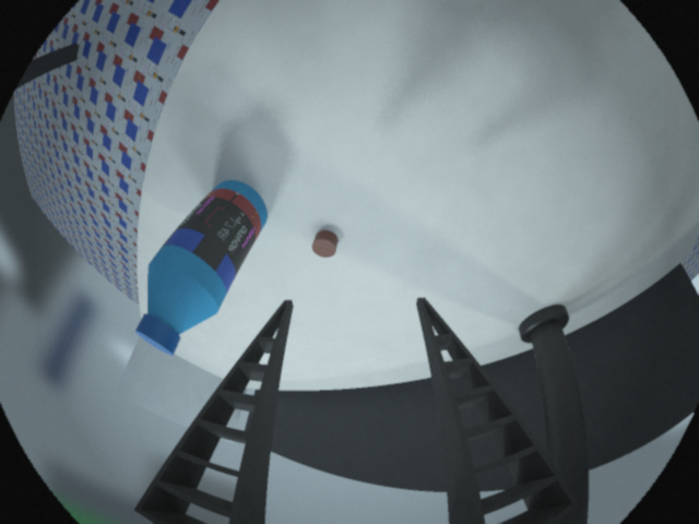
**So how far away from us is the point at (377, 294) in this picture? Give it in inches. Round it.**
Around 11 inches

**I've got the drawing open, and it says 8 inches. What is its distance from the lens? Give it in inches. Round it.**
8 inches

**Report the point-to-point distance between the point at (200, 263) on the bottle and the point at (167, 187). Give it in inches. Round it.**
Around 4 inches

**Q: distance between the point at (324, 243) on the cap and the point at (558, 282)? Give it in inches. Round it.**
Around 9 inches

